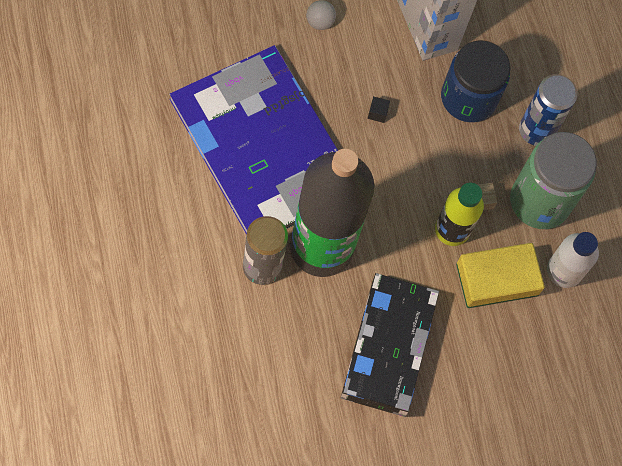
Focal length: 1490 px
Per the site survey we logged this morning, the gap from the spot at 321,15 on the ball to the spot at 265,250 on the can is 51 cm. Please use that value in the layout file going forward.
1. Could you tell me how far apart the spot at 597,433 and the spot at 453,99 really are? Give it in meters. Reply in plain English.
I get 0.62 m.
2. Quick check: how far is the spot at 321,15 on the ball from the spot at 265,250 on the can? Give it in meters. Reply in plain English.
It comes to 0.51 m.
